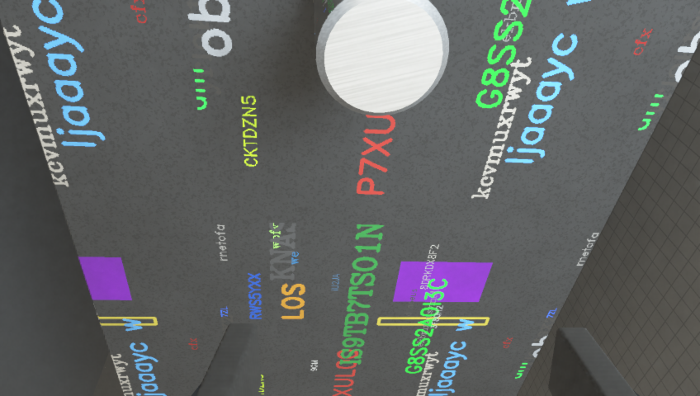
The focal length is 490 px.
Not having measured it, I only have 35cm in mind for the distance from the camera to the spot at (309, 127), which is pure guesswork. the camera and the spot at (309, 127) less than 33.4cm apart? No.
